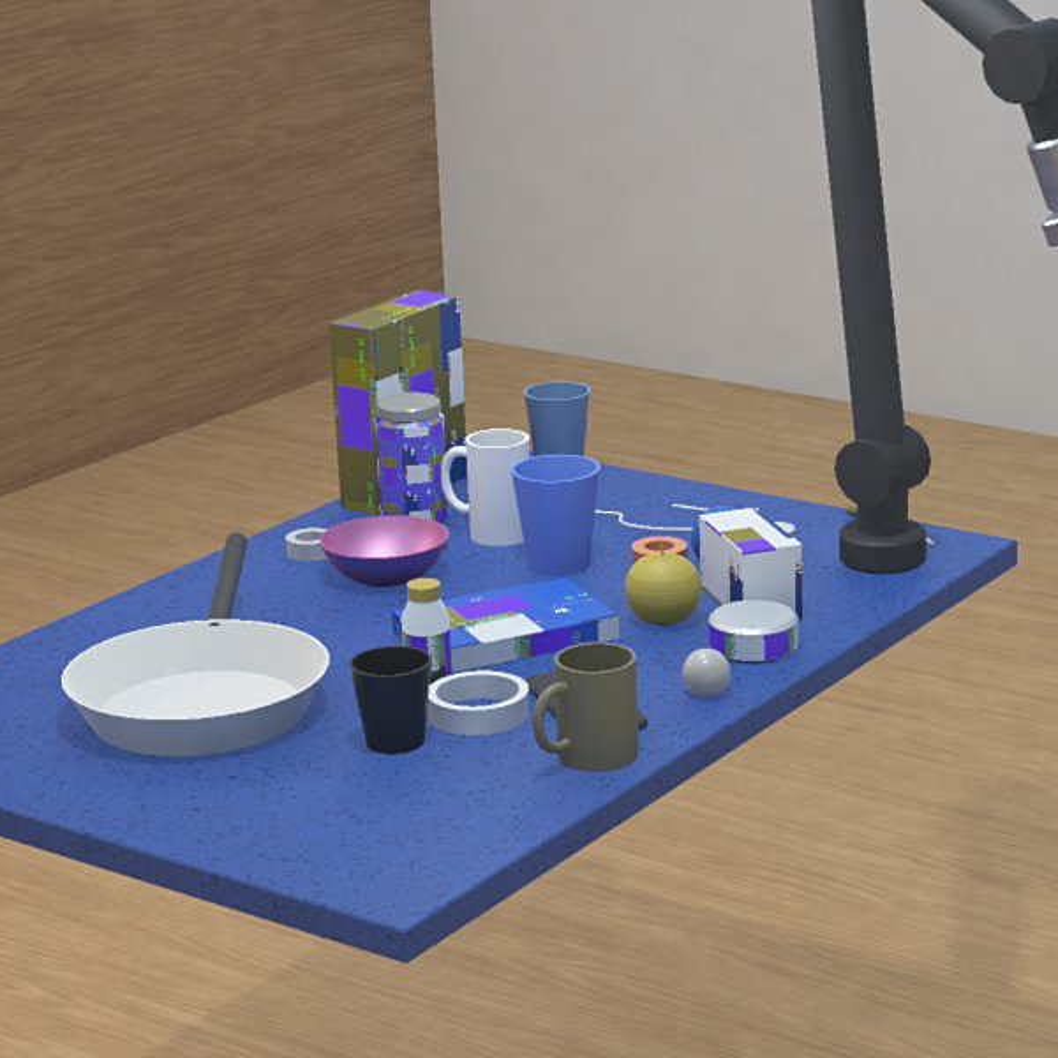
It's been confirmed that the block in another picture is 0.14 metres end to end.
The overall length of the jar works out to 0.13 metres.
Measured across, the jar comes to 0.07 metres.
